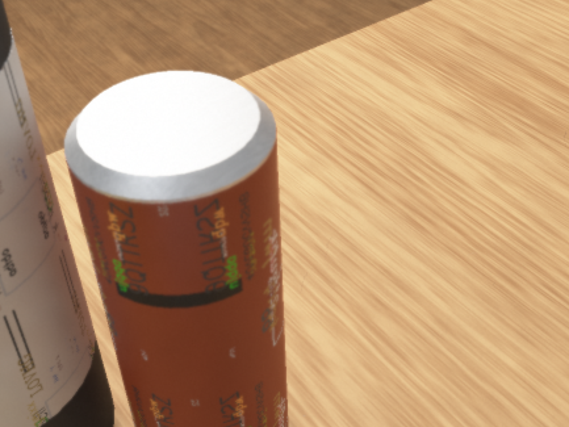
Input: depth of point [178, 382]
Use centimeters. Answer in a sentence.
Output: It's 23.2 centimeters away.
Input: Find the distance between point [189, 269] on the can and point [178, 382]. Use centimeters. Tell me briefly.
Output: approx 4.5 centimeters
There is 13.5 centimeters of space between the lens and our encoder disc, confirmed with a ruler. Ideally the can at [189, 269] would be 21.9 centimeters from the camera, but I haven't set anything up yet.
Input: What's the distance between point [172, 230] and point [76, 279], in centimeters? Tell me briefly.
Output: Roughly 7.3 centimeters.
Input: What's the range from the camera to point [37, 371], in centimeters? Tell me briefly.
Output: Depth: 23.7 centimeters.
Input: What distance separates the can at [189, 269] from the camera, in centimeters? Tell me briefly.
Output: 20.3 centimeters, roughly.
